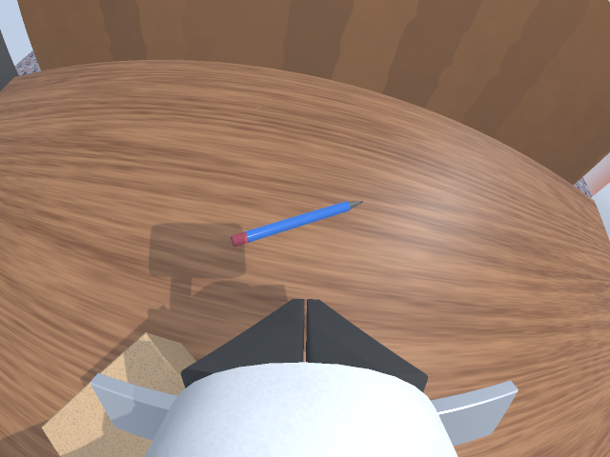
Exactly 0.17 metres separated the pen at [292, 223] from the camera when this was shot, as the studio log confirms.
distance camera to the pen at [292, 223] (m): 0.17
